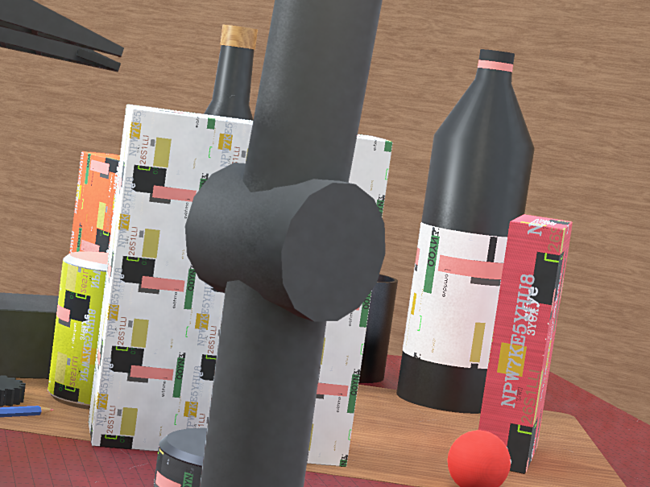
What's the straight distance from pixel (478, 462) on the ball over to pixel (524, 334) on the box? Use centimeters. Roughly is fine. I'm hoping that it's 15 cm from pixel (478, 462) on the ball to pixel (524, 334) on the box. 12 cm
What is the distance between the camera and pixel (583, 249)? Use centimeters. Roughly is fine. 433 cm
